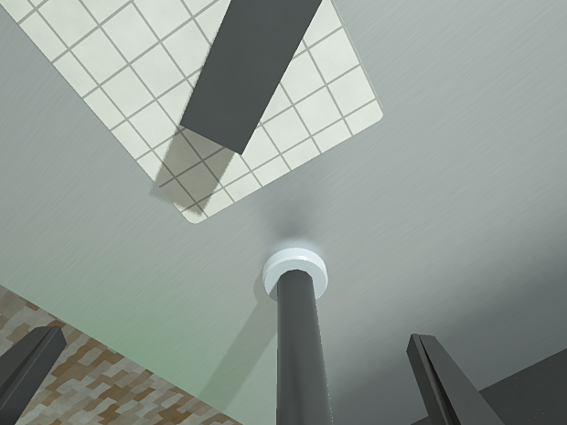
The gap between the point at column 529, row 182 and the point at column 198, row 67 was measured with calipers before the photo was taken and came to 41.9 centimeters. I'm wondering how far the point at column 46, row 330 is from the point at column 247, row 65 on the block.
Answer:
26.9 centimeters
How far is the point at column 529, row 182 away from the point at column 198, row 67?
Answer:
41.9 centimeters
